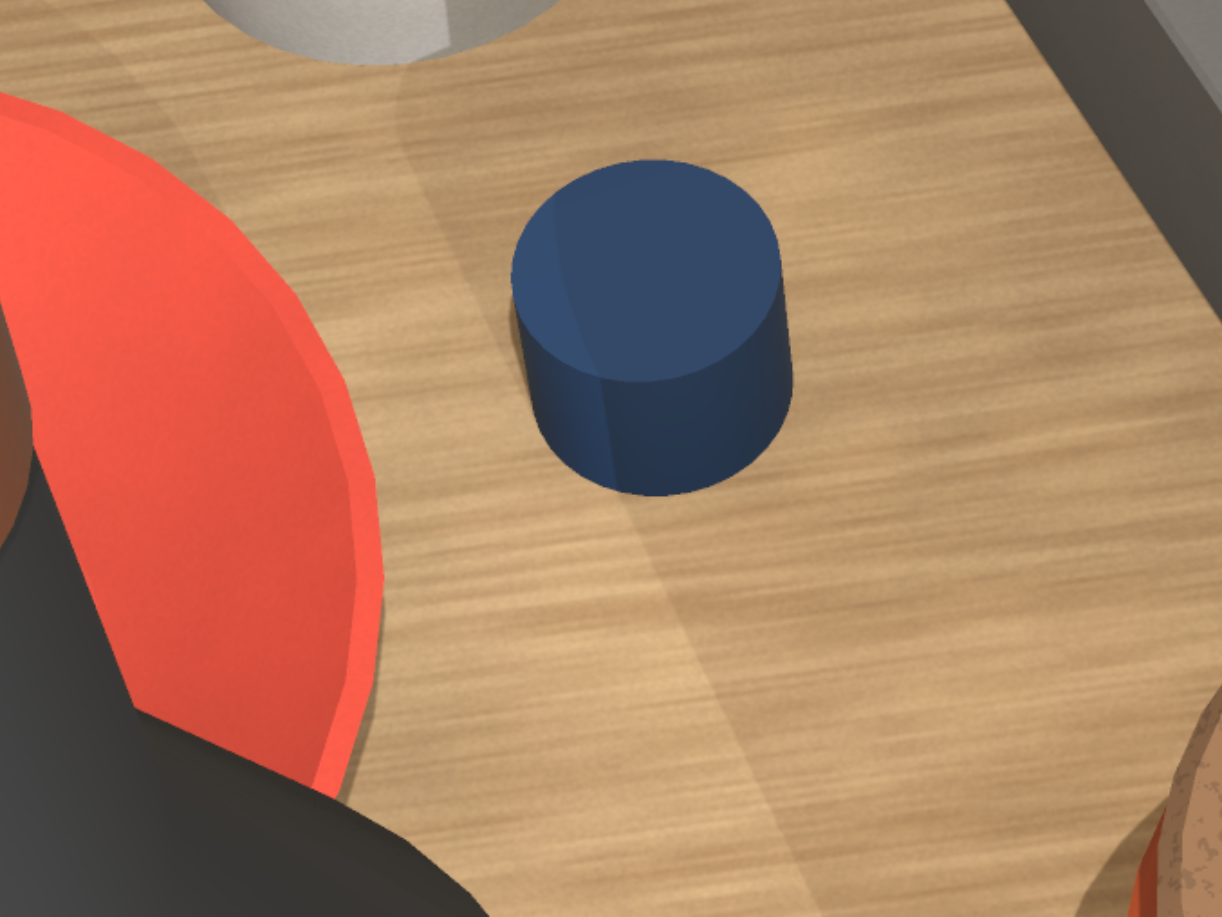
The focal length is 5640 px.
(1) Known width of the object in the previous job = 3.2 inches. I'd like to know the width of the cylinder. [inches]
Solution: about 1.2 inches
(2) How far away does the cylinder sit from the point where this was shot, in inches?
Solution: about 24.7 inches
